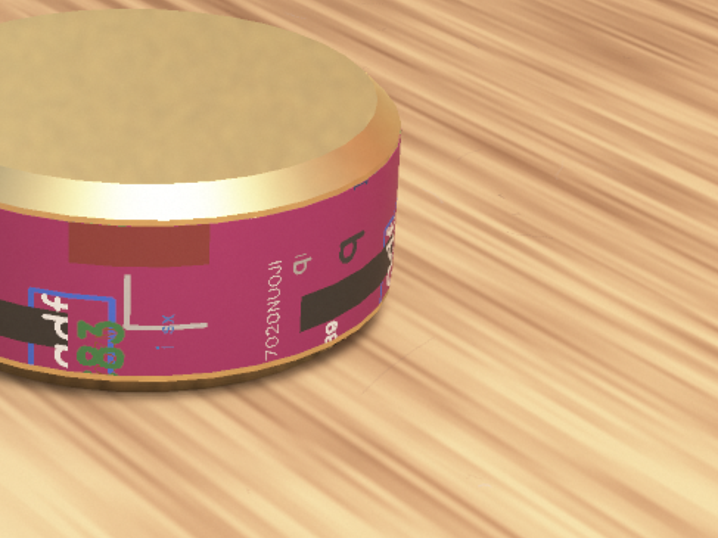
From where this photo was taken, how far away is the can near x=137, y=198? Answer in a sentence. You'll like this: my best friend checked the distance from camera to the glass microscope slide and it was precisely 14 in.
I'd estimate 14.9 in.

